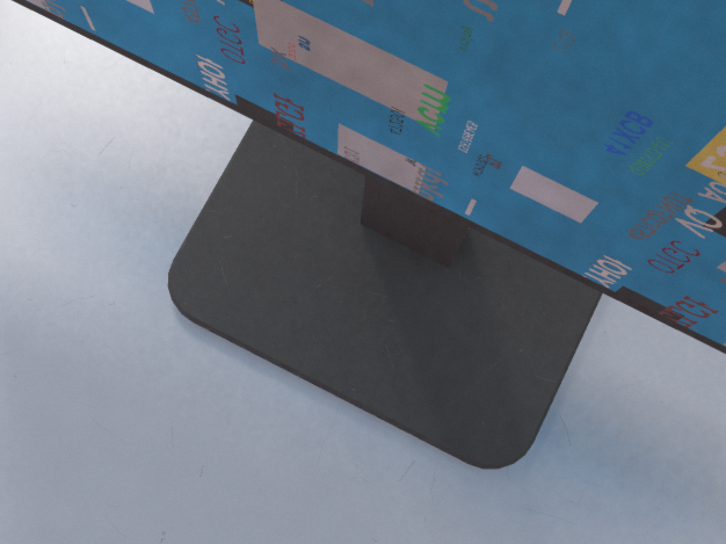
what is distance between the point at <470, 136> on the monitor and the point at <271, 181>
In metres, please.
0.234 m
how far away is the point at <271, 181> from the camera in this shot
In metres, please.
0.584 m
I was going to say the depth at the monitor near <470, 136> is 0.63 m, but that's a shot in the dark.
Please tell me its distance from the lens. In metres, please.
0.368 m
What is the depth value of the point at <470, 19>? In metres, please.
0.292 m
